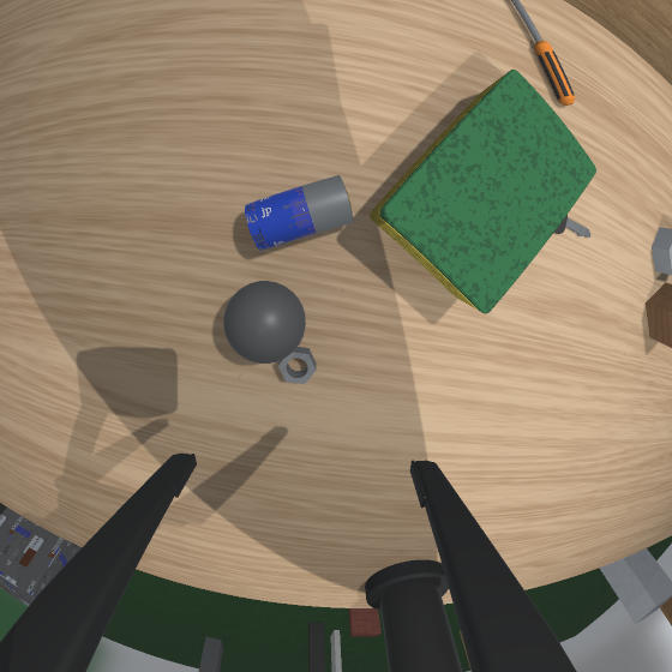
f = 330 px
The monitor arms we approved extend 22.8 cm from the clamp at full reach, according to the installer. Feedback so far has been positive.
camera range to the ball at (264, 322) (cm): 14.9
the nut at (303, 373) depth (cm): 19.7
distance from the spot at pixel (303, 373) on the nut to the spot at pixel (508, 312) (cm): 13.6
